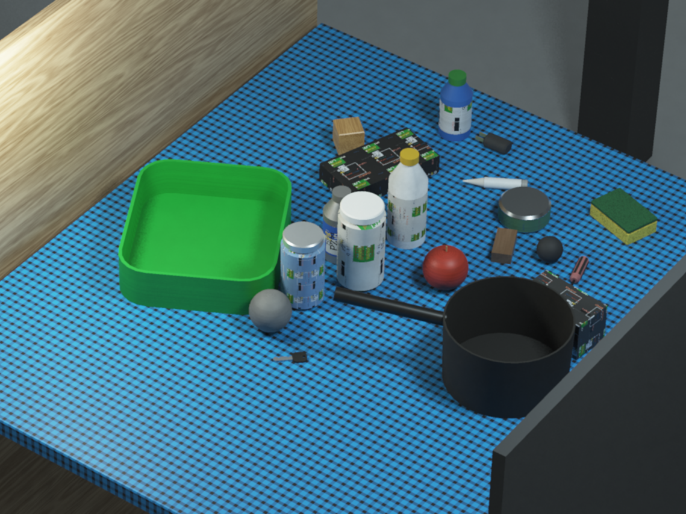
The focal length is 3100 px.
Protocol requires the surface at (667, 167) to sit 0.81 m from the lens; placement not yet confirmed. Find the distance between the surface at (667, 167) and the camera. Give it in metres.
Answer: 6.66 m.
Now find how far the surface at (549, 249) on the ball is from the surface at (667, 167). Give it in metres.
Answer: Close to 1.79 m.
